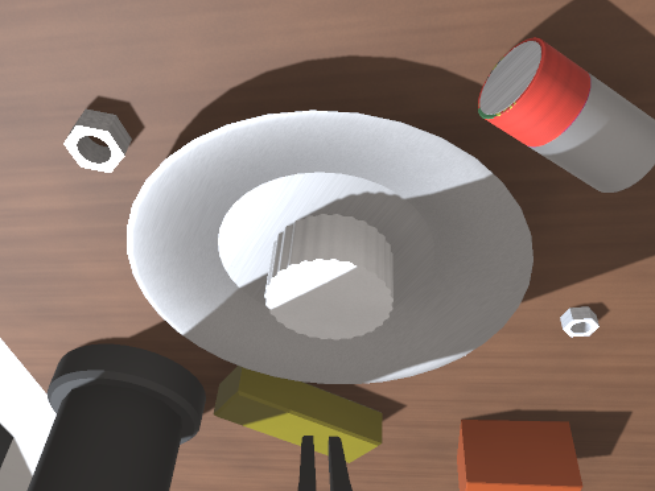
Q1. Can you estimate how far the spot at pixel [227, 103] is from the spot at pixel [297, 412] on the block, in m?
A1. 0.179 m

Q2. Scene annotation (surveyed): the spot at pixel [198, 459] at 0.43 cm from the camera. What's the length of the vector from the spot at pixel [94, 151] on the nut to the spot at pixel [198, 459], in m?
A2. 0.275 m

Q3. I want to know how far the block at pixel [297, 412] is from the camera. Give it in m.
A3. 0.326 m

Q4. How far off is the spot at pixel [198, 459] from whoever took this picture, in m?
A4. I think there's been a mix-up: it looks like 0.427 m, not 0.43 cm.

